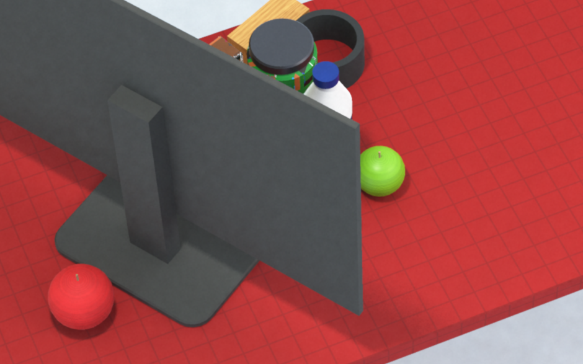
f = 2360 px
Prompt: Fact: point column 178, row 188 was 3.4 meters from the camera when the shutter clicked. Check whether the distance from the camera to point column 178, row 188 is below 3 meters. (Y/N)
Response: N

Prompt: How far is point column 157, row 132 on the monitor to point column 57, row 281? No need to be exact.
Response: roughly 0.3 meters

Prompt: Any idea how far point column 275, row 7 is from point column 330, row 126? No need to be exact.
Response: roughly 0.8 meters

